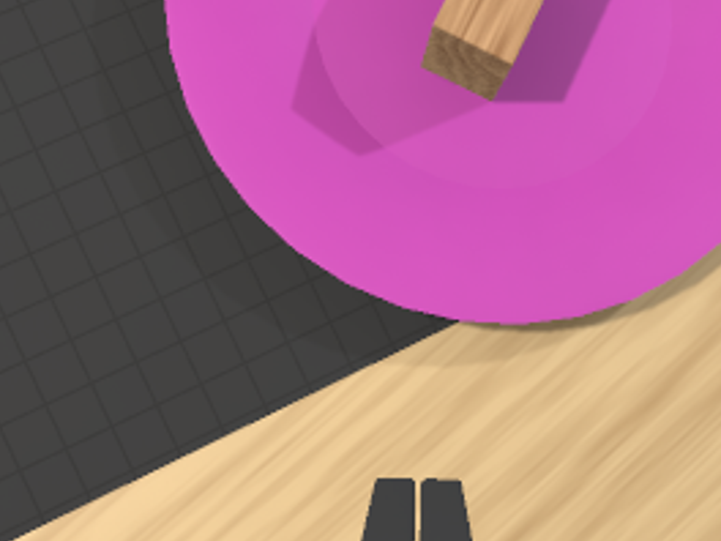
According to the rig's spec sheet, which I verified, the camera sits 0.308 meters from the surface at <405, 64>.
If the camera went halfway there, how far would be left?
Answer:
0.154 meters
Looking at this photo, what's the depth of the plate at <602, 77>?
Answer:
0.31 meters
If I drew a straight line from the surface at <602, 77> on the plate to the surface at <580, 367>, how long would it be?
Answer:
0.101 meters
